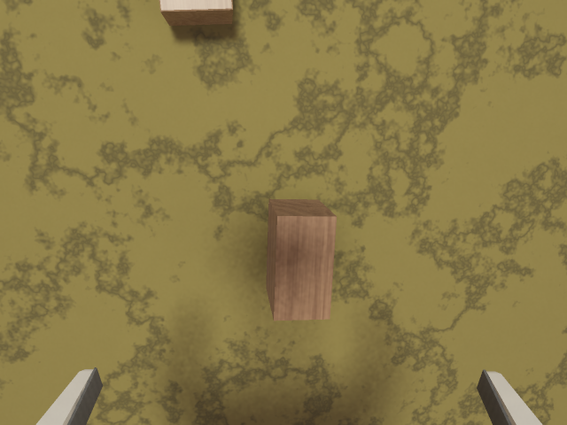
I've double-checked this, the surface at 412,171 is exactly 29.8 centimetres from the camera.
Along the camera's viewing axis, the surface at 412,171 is 29.8 centimetres out.
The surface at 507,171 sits 30.7 centimetres from the camera.
